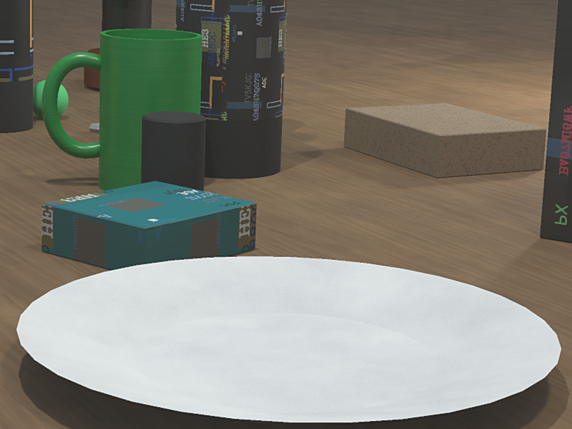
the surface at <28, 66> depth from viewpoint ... 113.1cm
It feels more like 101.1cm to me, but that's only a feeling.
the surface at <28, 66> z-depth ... 113.1cm
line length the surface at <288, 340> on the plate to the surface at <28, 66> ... 56.3cm
